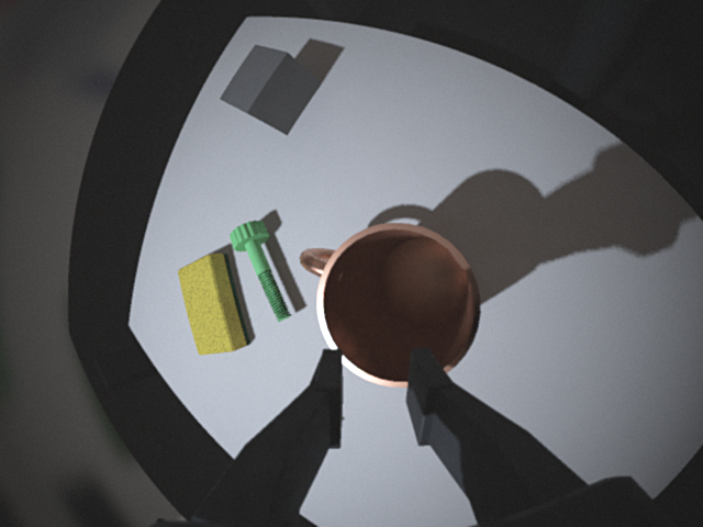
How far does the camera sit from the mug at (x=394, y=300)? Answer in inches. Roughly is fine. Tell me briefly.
The camera is 9 inches from the mug at (x=394, y=300).
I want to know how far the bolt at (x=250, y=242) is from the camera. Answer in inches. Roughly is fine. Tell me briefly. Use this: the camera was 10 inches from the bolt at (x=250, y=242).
That's 10 inches.
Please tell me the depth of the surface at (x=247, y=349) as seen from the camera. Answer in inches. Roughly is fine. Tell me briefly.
12 inches from the camera.
